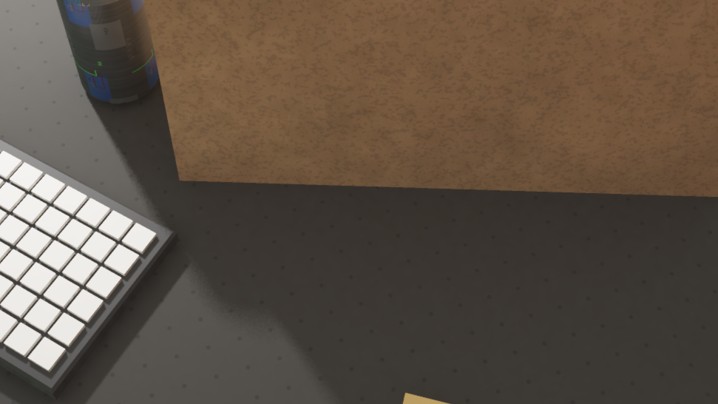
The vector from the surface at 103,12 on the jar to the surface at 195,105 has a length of 3.6 inches.
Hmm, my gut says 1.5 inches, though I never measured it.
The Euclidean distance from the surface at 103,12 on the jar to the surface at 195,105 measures 3.6 inches.
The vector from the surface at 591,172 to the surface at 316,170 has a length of 7.3 inches.
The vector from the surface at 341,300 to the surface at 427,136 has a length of 4.7 inches.
